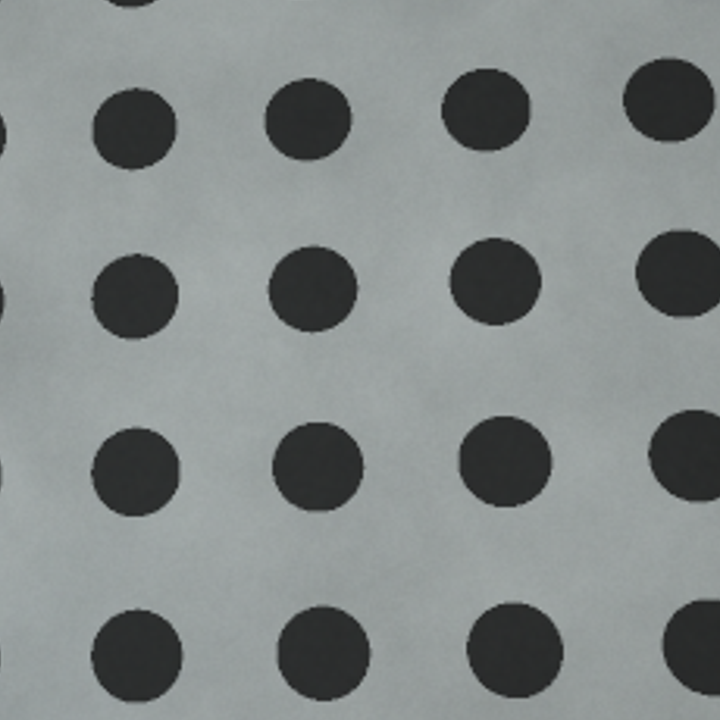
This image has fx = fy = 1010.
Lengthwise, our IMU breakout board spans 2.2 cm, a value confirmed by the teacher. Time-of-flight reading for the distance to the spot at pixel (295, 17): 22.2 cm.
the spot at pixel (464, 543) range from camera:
19.6 cm
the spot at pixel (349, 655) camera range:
18.9 cm
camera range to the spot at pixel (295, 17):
22.2 cm
